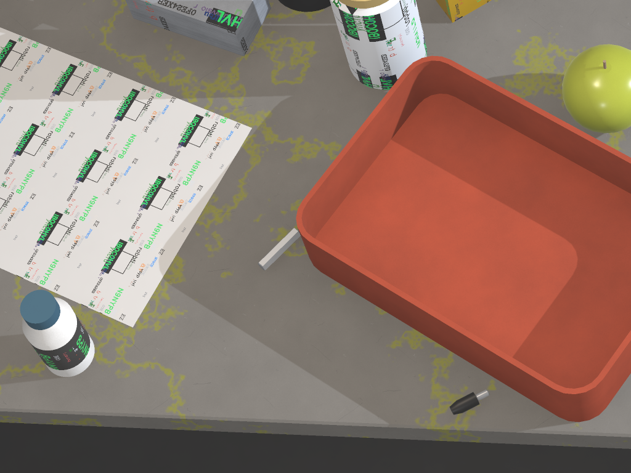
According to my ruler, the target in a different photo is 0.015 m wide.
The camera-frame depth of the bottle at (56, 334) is 1.73 m.
